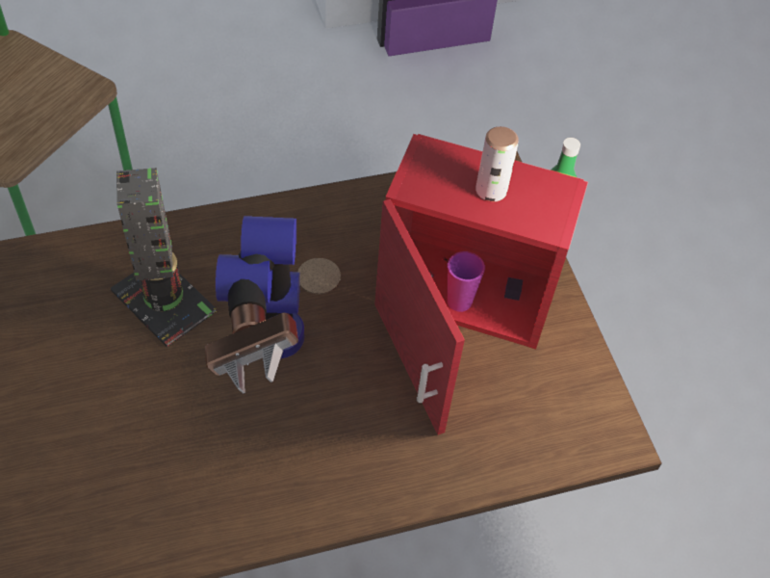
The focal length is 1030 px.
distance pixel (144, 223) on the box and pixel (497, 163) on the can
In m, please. Approximately 0.59 m
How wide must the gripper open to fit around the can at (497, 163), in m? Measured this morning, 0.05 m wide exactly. 0.05 m
